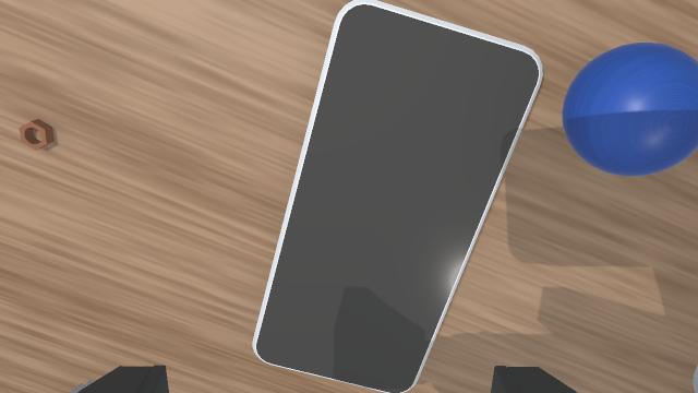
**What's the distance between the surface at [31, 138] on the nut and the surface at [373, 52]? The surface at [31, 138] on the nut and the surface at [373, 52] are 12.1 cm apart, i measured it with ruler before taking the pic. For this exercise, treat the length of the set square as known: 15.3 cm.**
12.1 cm

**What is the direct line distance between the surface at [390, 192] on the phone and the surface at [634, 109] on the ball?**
Approx. 7.5 cm

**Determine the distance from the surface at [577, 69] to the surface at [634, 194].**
Approx. 5.1 cm

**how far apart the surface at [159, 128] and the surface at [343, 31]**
Approx. 7.2 cm

